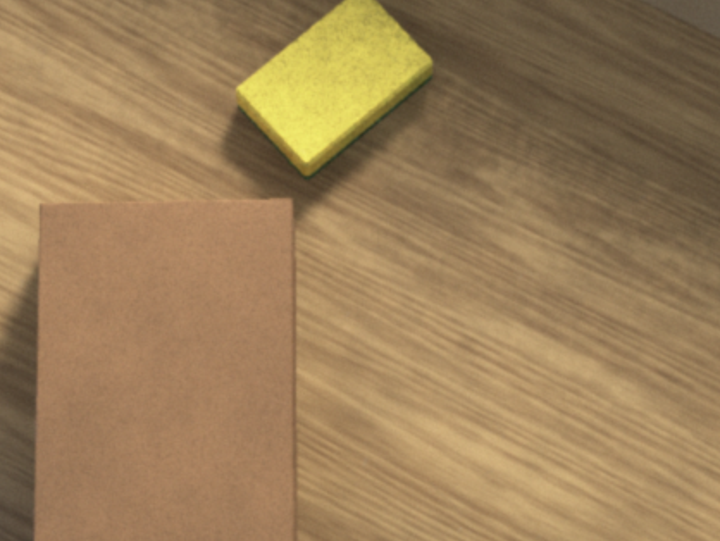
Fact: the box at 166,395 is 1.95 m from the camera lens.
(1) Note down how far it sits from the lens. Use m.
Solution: 1.95 m
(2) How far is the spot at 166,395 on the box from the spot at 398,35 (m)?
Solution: 0.26 m
